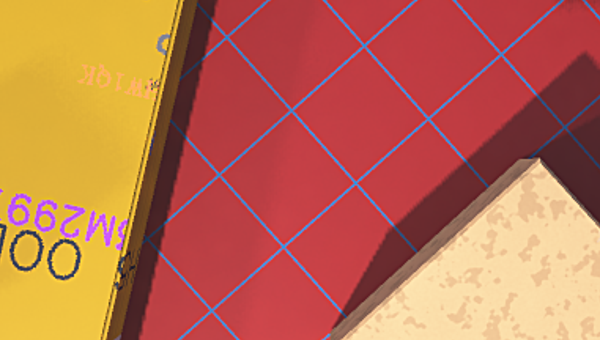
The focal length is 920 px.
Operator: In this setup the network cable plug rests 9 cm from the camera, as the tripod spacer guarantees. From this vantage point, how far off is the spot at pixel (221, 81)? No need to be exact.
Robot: About 23 cm from the camera.
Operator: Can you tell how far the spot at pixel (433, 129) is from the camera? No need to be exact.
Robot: Its depth is about 23 cm.
